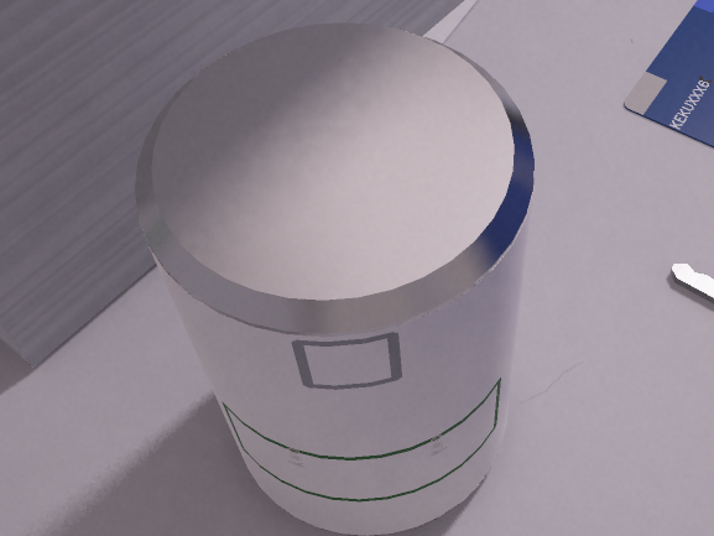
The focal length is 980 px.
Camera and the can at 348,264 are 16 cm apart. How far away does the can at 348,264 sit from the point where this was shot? The depth of the can at 348,264 is 16 cm.
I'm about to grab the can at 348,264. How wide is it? Measured across, the can at 348,264 comes to 6.8 cm.
